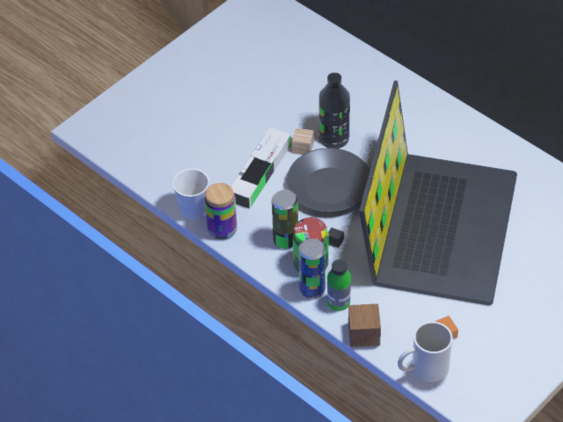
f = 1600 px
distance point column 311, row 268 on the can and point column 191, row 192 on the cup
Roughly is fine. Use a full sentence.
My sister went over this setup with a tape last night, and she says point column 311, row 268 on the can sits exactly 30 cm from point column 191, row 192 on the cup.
The segment joining point column 311, row 268 on the can and point column 191, row 192 on the cup has a length of 30 cm.
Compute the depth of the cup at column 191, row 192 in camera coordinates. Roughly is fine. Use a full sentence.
Relative to the camera, the cup at column 191, row 192 sits at a depth of 272 cm.
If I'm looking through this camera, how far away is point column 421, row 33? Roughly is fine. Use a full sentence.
Point column 421, row 33 has a depth from the camera of 284 cm.
